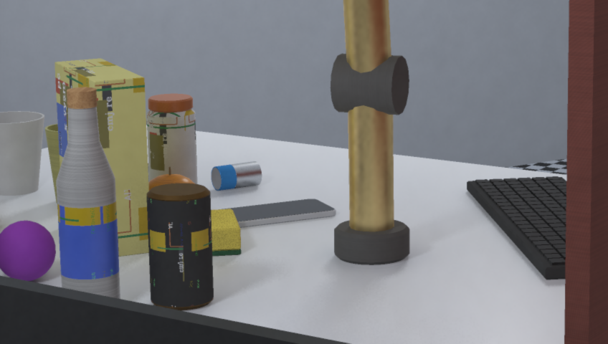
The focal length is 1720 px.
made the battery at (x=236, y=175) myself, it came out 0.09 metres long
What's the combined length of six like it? 0.54 metres
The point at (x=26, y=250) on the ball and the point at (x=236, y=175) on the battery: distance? 0.67 metres
